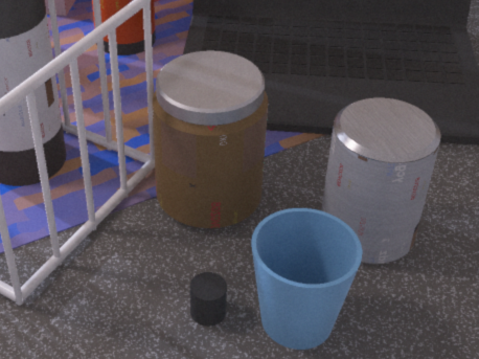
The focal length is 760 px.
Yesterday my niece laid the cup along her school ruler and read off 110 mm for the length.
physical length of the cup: 110 mm.
